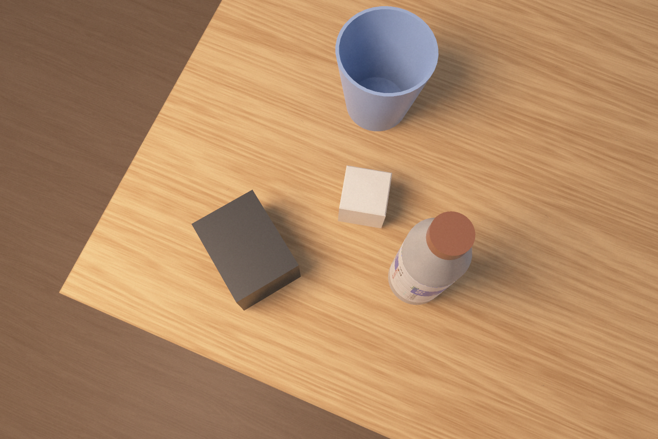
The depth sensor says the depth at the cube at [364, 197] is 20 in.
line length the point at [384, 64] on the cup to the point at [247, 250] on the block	9.1 in
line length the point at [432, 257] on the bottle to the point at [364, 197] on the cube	4.9 in
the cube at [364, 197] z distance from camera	20 in
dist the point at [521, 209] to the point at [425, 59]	6.7 in
